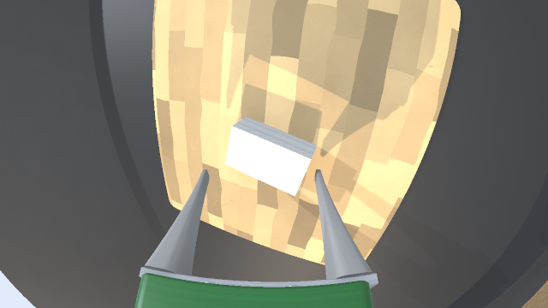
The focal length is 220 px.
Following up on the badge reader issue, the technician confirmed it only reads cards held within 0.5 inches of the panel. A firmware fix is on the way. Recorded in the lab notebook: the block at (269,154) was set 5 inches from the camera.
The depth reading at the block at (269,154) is 5 inches.
